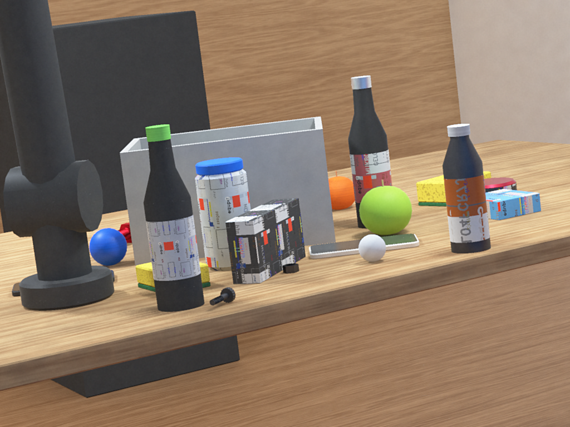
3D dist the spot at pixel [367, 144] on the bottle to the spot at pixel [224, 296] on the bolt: 0.51 metres
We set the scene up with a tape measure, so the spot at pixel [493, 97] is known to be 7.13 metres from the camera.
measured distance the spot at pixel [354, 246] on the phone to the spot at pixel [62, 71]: 2.14 metres
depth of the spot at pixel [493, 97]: 7.13 metres
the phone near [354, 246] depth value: 2.26 metres
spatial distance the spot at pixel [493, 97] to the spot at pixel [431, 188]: 4.63 metres
